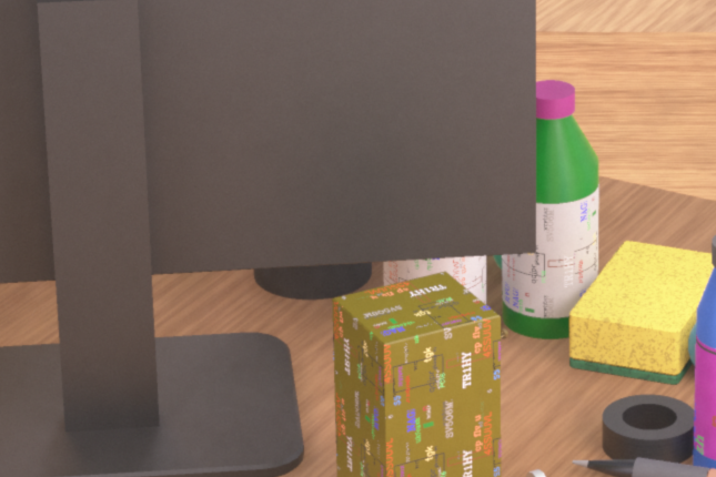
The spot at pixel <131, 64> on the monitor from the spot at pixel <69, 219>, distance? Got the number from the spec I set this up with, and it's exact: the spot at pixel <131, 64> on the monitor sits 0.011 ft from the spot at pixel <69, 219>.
Roughly 0.3 ft. The 0.011 ft figure must have the wrong number or unit.
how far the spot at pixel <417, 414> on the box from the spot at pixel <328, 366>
0.8 ft
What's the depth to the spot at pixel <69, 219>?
6.5 ft
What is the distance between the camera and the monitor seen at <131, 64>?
6.4 ft
